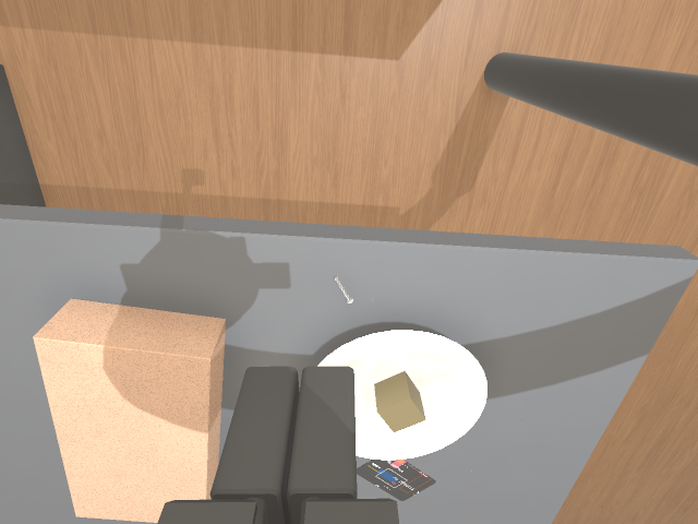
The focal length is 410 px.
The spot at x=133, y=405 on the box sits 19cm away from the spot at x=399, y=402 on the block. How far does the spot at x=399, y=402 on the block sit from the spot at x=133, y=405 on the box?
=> 19cm.
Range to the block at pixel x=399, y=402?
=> ~30.7cm.
